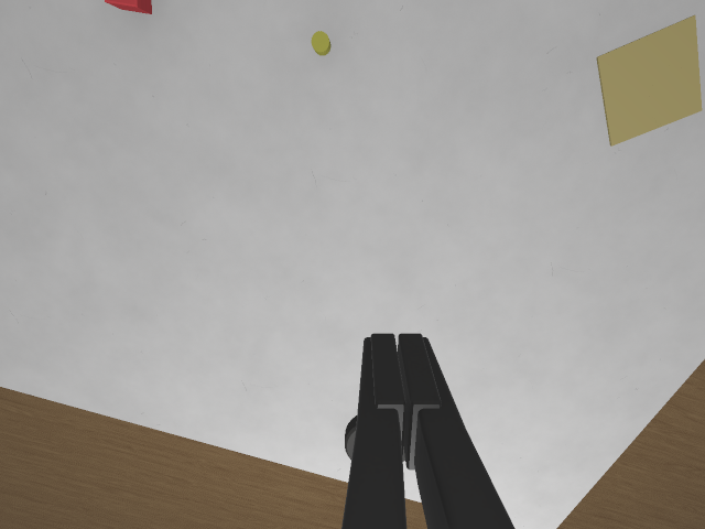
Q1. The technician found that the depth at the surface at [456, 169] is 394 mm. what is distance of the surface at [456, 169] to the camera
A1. 394 mm

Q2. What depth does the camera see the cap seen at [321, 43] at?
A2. approximately 332 mm

